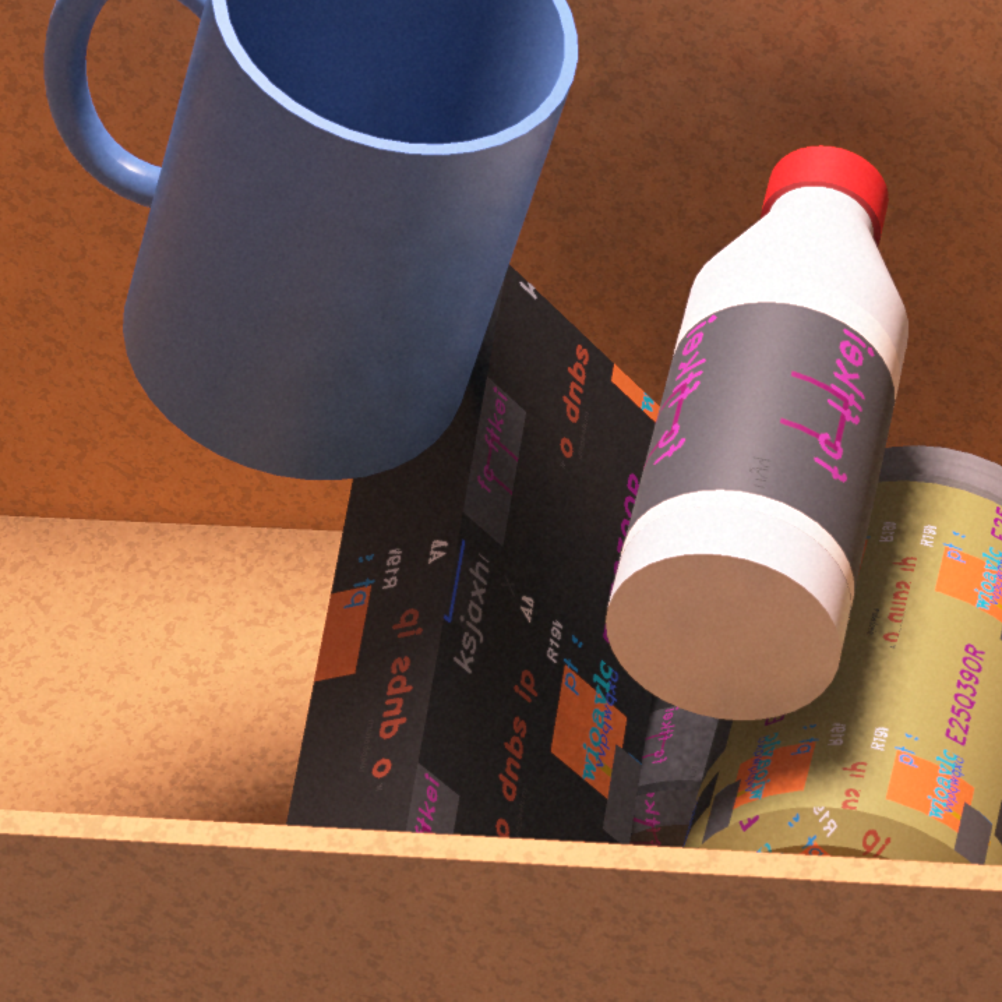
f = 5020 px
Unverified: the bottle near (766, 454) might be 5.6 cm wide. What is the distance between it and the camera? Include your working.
True size ≈ 5.3 cm
Endpoints: (661, 407), (883, 456)
Size in pixels = sqrt((883 - 661)^2 + (456 - 407)^2) = 227 px
Distance = focal length * true size / size in pixels = 5020 * 5.3 / 227 = 117.2 cm
